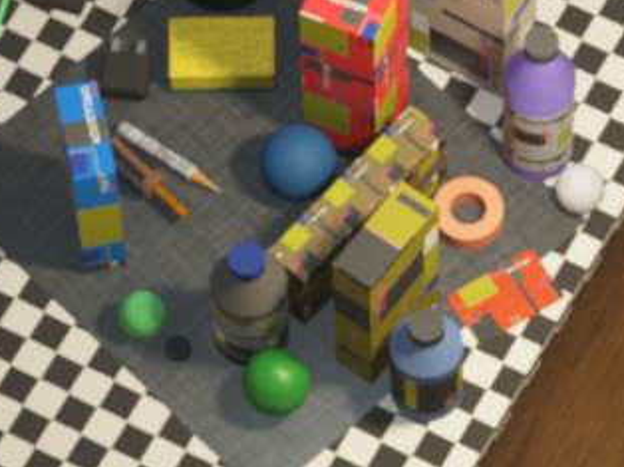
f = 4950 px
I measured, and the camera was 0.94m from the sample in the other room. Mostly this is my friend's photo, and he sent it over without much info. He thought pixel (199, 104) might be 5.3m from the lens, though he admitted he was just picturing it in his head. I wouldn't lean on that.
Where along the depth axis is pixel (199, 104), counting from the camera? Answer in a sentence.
It's roughly 4.27m from the lens.
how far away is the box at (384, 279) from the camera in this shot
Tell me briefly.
Close to 4m.
